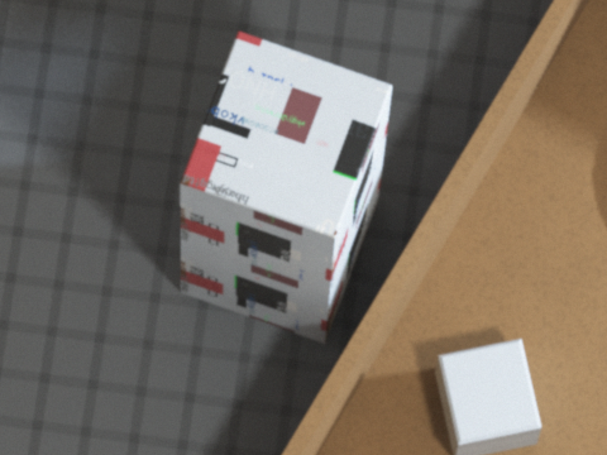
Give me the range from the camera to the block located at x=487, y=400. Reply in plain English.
The distance between the lens and the block located at x=487, y=400 is 2.5 m.
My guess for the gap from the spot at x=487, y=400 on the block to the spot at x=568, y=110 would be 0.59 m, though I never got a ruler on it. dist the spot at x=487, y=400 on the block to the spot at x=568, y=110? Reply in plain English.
As the crow flies, the spot at x=487, y=400 on the block to the spot at x=568, y=110 is 0.16 m.
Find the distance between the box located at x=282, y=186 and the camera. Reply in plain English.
In camera coordinates, the box located at x=282, y=186 has a depth of 2.36 m.
